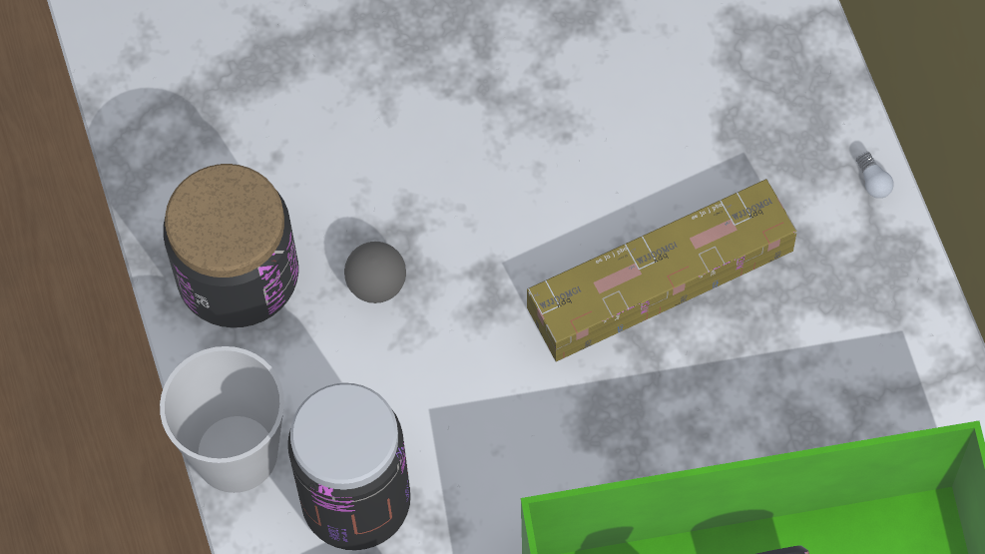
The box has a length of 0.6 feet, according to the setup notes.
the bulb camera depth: 6.5 feet
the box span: 0.6 feet
